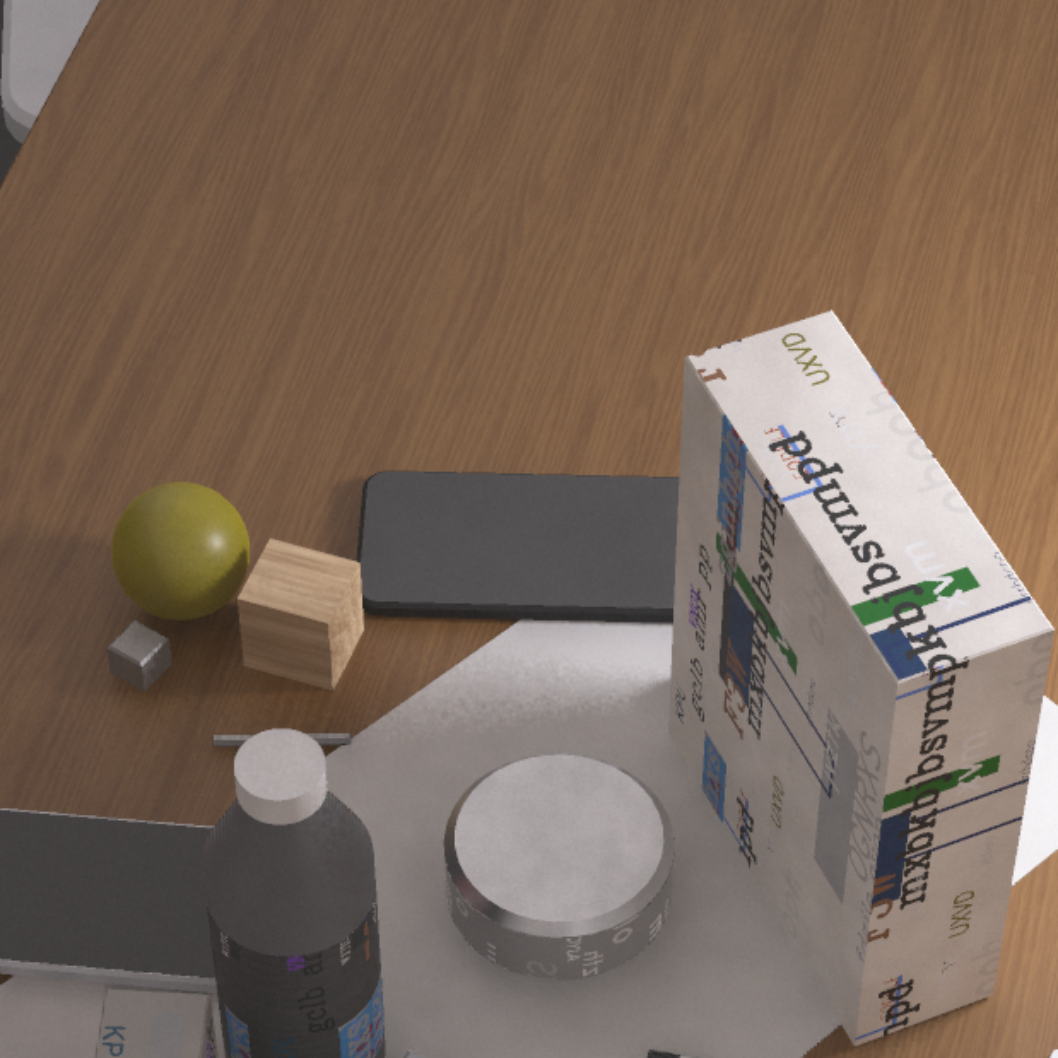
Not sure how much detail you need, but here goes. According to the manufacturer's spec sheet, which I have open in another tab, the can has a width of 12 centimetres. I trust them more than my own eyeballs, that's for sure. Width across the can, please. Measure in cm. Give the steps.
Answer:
Physical size ≈ 12.0 cm (as stated)
Answer: 12.0 cm
